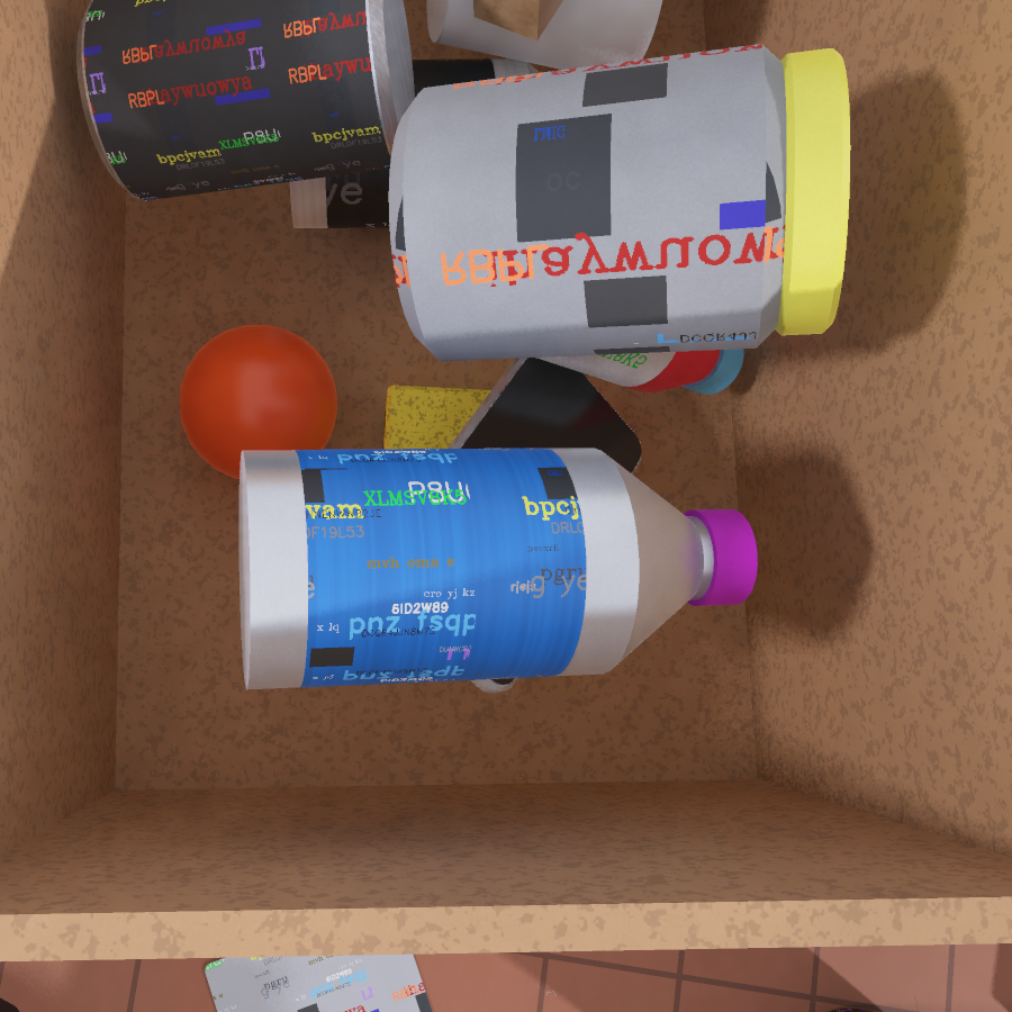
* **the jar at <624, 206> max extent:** 119 mm
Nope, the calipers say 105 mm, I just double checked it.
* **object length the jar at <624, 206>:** 105 mm
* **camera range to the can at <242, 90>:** 304 mm
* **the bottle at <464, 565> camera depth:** 238 mm
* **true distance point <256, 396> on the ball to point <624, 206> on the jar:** 154 mm
